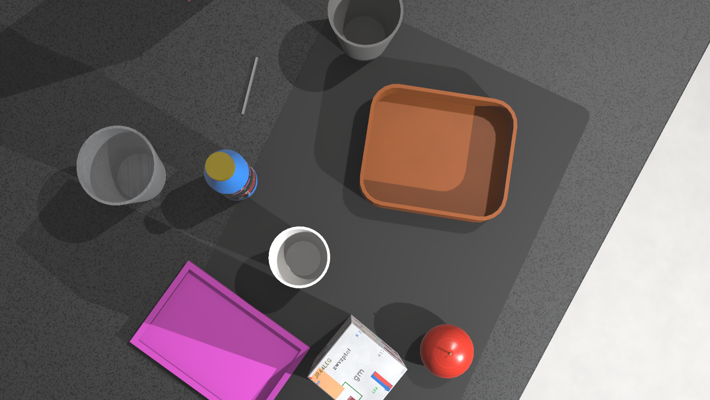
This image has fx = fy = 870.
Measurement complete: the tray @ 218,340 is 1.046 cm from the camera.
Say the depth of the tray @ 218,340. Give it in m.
1.046 cm can't be right. It looks like about 1.046 m.
